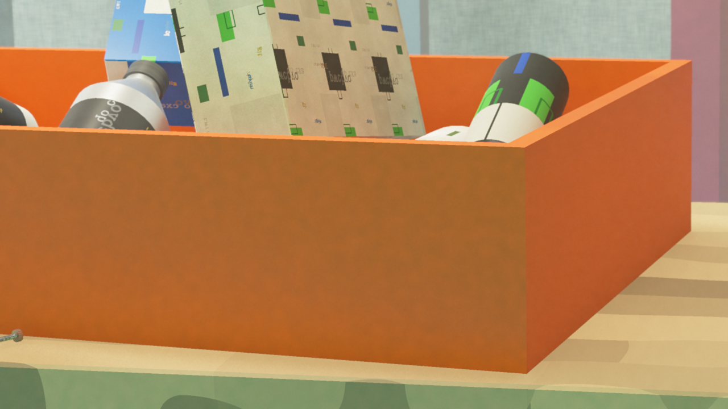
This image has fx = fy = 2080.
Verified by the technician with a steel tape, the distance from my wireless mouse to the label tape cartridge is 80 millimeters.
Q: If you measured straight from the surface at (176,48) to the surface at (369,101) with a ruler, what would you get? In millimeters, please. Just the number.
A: 198
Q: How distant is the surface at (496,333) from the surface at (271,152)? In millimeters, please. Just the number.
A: 155
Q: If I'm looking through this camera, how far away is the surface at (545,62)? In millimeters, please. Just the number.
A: 1393
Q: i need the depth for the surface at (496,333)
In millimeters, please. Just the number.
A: 1088
